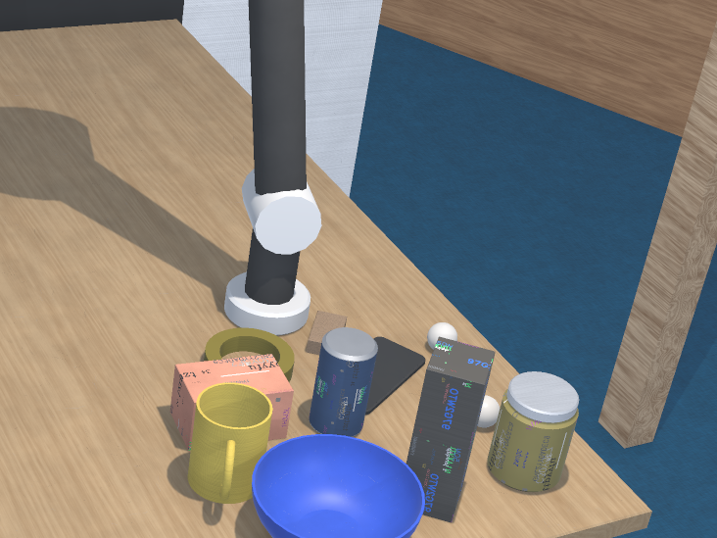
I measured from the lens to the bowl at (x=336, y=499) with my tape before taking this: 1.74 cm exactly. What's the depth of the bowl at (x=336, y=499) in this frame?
1.74 cm can't be right. It looks like about 1.74 m.
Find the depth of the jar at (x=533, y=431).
1.76 m
